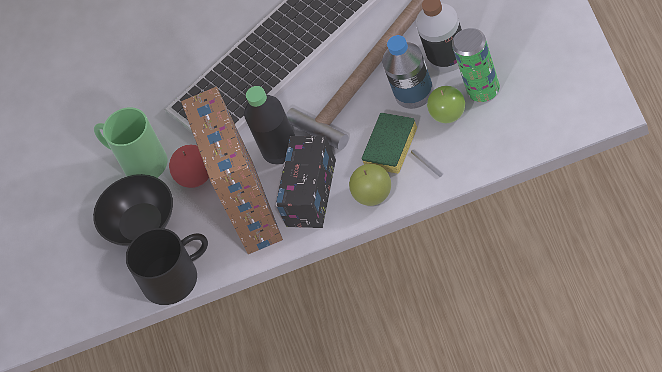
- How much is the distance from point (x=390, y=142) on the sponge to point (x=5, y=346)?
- Around 0.68 m, point to point.
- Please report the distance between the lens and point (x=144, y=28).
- Maybe 3.85 m.
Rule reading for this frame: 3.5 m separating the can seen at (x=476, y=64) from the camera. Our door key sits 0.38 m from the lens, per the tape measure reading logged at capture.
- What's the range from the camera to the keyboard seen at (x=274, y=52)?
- That's 3.72 m.
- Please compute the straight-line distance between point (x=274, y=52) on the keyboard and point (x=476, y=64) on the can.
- 0.38 m
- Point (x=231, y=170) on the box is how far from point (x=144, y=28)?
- It comes to 0.56 m.
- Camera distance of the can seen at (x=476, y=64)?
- Using the given value, 3.5 m.
